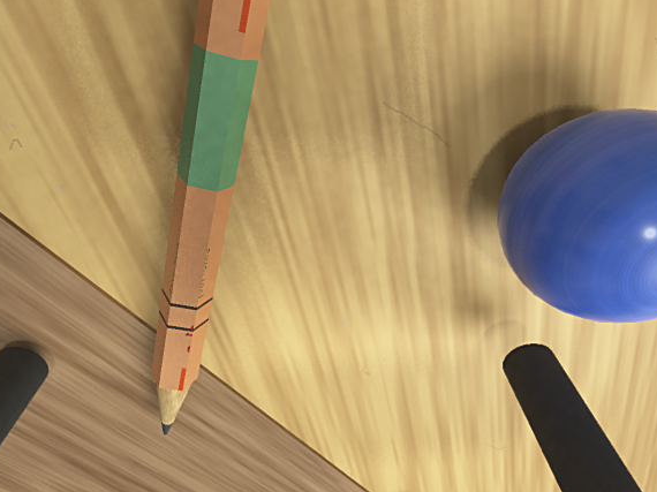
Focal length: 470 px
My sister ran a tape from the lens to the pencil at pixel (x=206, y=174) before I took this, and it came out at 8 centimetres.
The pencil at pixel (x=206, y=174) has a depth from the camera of 8 centimetres.
